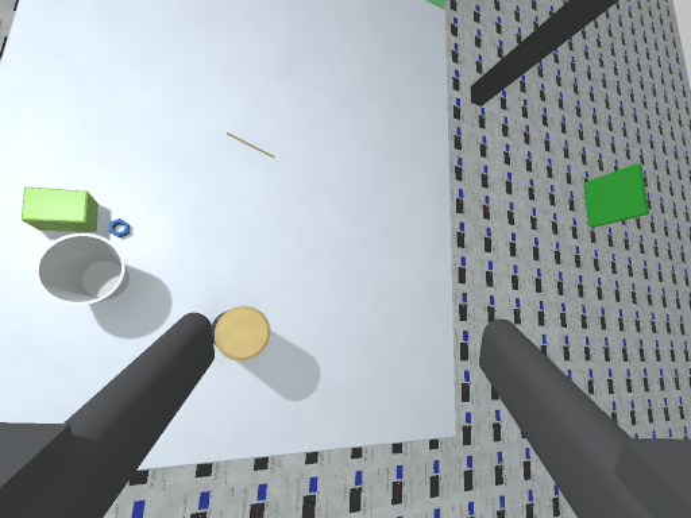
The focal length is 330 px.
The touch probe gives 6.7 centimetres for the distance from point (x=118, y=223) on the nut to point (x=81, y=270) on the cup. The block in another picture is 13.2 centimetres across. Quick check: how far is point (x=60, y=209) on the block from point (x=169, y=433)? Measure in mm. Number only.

280

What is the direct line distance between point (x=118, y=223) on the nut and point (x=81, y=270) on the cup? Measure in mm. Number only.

67

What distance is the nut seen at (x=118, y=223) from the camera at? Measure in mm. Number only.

405

